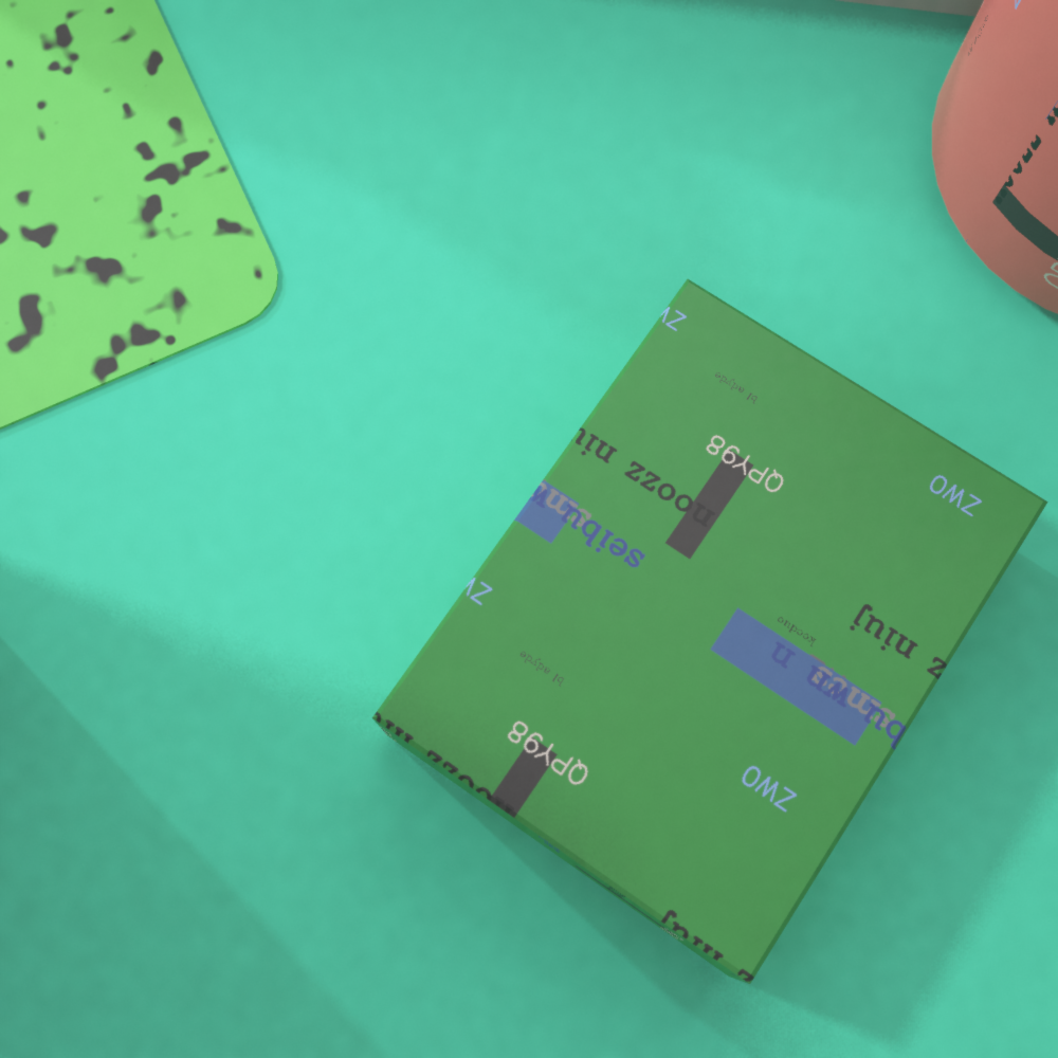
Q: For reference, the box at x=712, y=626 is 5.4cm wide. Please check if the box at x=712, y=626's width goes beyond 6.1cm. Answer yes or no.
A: no
